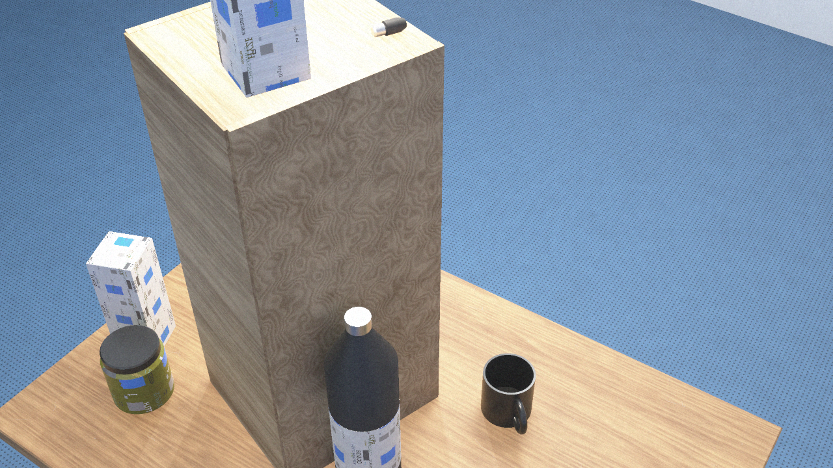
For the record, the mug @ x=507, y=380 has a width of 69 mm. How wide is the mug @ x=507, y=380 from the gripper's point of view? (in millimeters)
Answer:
69
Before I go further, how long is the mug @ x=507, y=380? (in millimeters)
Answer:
103
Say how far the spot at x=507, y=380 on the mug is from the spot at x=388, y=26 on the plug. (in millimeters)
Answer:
594
